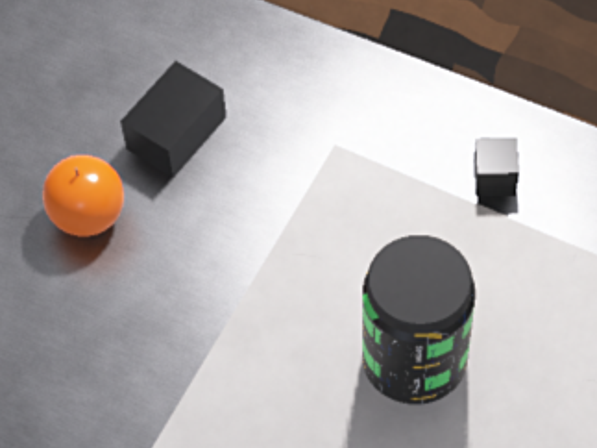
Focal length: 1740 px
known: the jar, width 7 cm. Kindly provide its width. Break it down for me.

Actual span ~ 7.0 cm (from the question)
There's nothing to calculate: the width is 7.0 cm.
